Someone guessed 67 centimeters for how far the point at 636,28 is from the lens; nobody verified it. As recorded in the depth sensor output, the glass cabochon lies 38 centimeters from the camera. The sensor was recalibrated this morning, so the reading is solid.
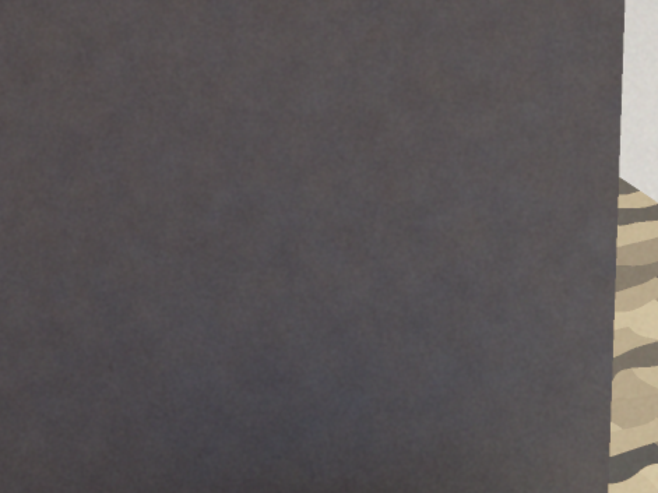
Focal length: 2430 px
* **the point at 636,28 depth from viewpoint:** 78 centimeters
